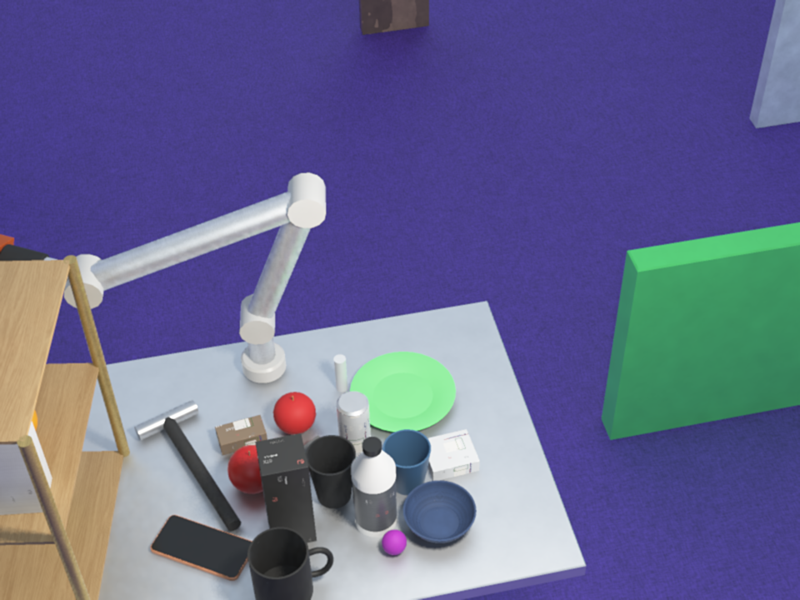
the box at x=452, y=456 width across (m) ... 0.08
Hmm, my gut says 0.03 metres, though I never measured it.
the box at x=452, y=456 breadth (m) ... 0.08
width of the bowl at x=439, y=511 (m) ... 0.11
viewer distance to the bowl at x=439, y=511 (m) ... 2.04
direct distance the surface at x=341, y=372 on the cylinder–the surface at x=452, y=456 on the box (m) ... 0.25
